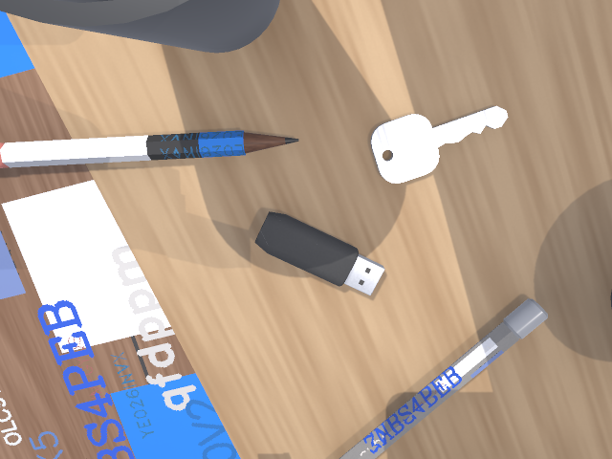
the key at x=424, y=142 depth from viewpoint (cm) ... 17.4
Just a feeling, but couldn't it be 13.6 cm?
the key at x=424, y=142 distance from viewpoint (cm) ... 17.4
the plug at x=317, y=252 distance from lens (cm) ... 17.6
